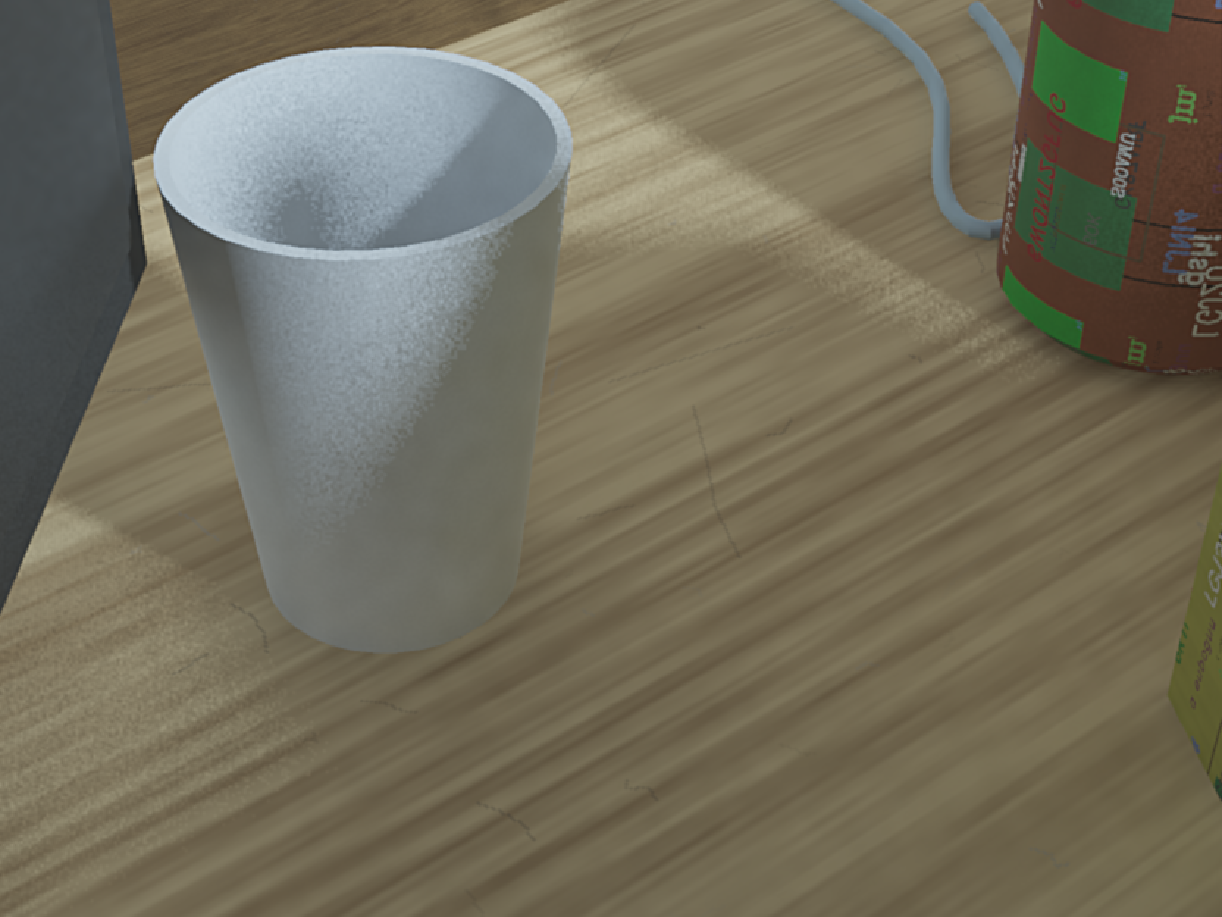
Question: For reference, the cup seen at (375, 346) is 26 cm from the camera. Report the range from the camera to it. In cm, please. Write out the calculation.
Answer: Distance from the camera ~ 26.0 cm, as given
So the depth is 26.0 cm.
